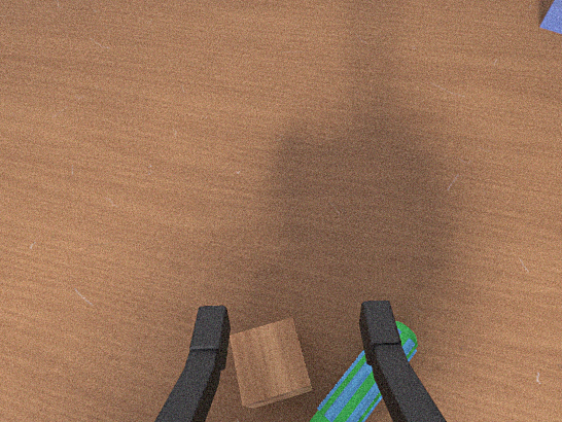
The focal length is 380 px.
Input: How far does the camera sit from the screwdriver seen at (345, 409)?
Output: 7 inches.
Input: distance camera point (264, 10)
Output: 14.5 inches.
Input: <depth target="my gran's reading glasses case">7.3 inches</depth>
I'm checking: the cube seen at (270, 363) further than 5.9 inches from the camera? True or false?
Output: True.
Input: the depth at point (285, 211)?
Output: 10.1 inches.
